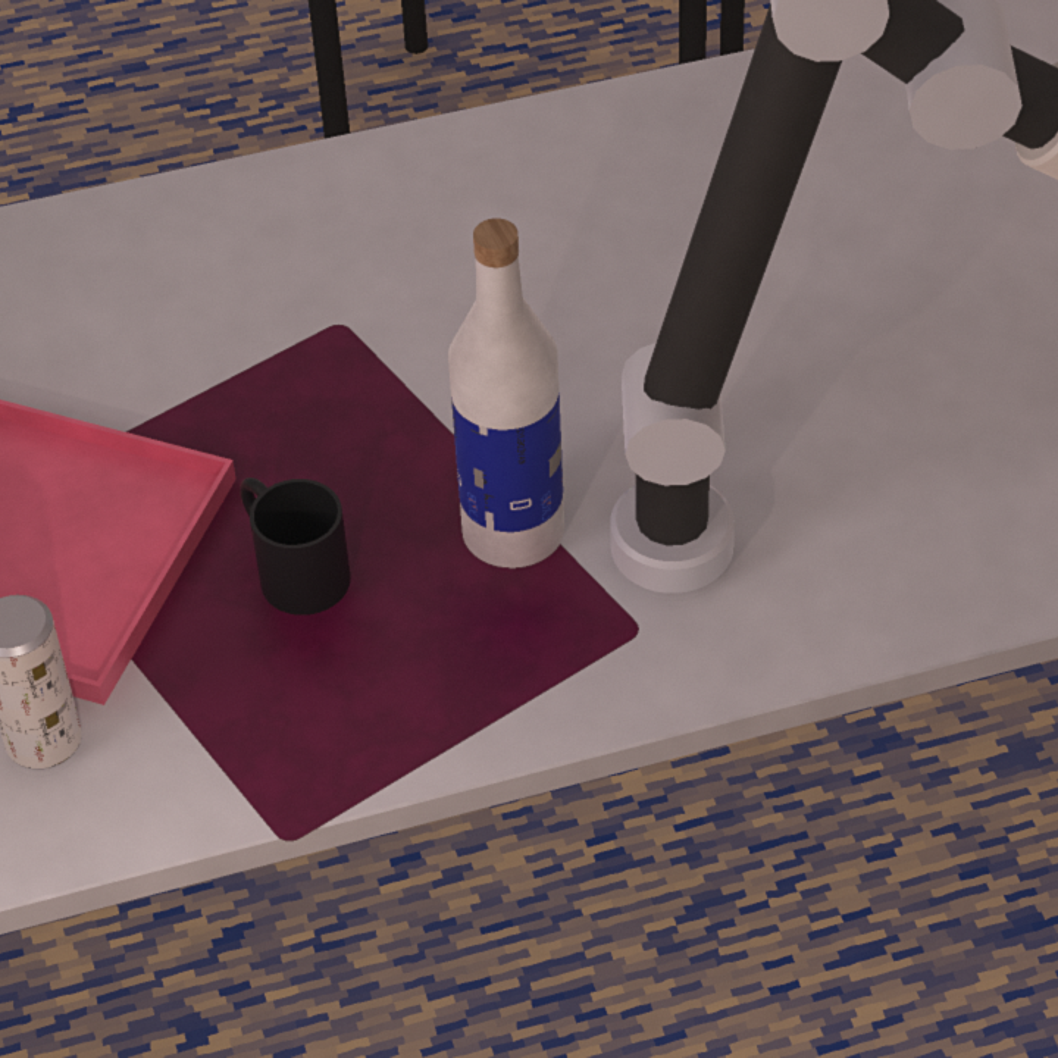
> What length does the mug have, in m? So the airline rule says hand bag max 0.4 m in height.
Looks like 0.1 m.
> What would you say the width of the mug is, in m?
My estimate is 0.06 m.
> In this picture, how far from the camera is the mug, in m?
I'd estimate 2.14 m.
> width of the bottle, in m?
I'd say 0.07 m.
